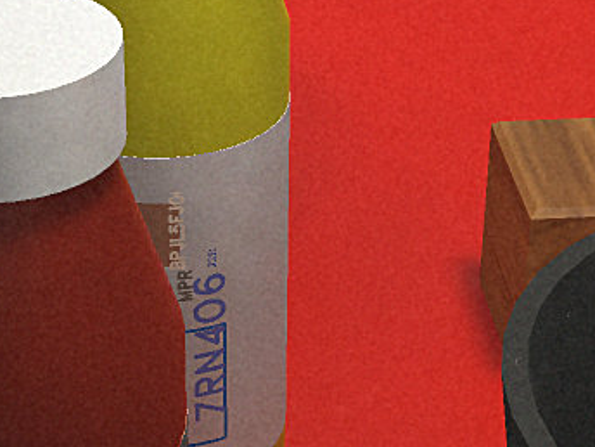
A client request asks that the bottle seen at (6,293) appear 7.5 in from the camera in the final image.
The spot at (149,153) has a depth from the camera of 11.3 in.
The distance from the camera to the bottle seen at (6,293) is 8.1 in.
